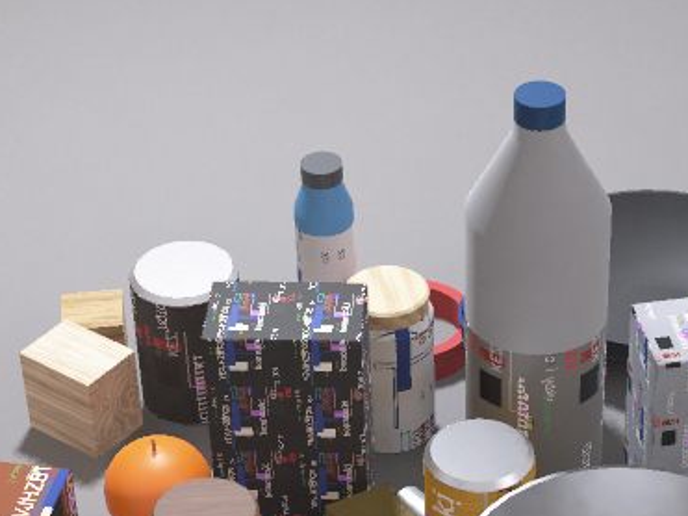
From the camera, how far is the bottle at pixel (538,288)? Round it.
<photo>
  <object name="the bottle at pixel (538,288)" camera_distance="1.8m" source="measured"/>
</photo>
The stated value is 1.8m.
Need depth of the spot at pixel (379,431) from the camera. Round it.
2m from the camera.
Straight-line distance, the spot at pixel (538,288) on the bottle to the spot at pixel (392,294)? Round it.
0.2m
